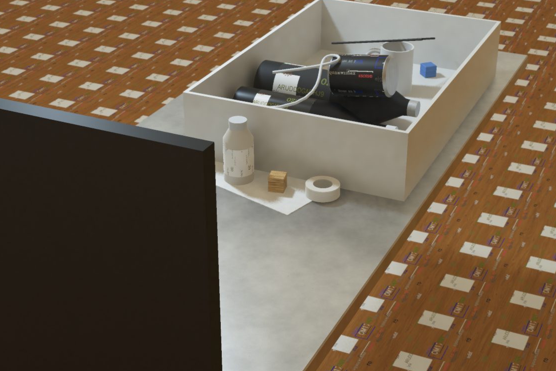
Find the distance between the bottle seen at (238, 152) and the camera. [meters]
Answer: approx. 1.61 metres
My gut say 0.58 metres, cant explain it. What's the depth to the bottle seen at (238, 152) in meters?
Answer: approx. 1.61 metres
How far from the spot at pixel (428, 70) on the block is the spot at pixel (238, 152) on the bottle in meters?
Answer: approx. 0.61 metres
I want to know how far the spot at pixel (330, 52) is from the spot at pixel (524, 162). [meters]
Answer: approx. 1.51 metres
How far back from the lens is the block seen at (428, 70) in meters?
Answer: approx. 2.05 metres
